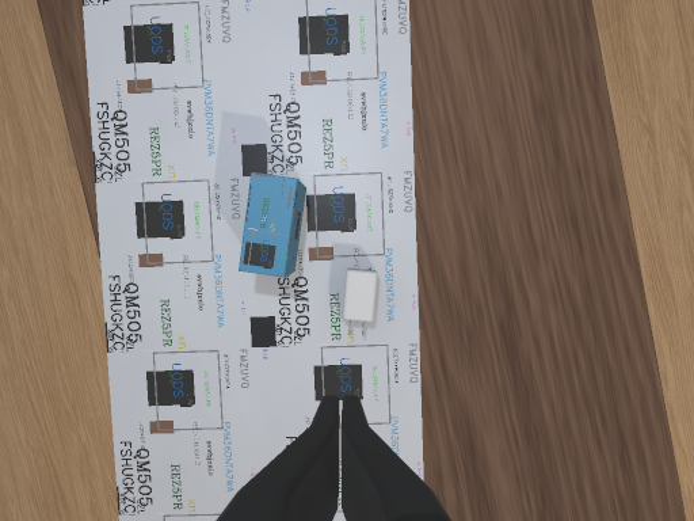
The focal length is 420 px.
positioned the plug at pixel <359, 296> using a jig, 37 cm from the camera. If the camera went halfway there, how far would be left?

18.5 cm

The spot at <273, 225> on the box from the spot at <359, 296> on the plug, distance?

9.9 cm

